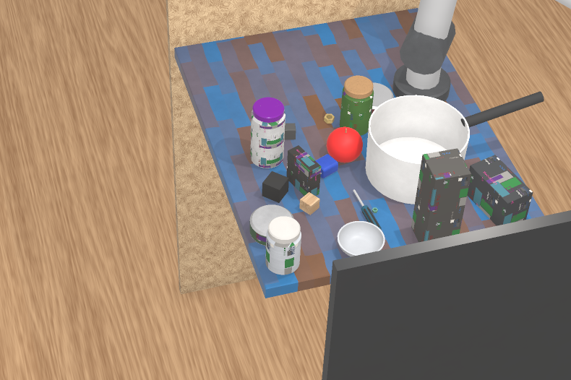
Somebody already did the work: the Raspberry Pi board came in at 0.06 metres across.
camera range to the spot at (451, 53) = 4.14 metres
